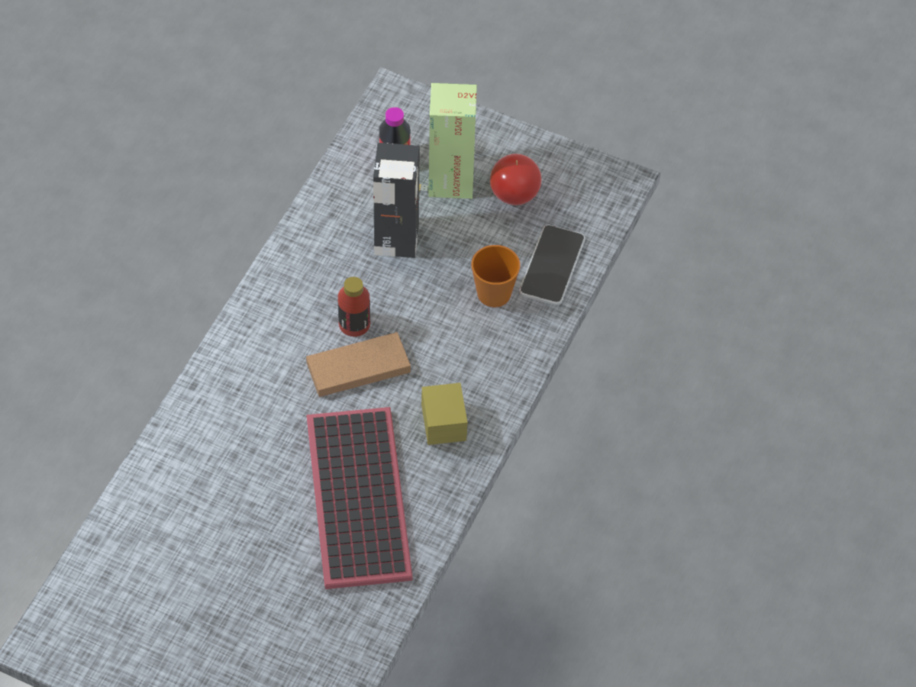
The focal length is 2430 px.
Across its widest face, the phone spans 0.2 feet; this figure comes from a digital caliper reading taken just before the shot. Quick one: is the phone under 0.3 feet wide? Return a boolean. True
